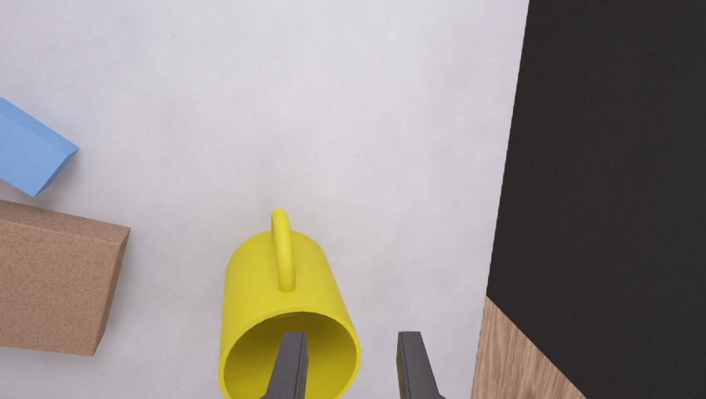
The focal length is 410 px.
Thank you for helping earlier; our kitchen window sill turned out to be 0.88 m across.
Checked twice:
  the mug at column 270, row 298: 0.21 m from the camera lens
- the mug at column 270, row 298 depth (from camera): 0.21 m
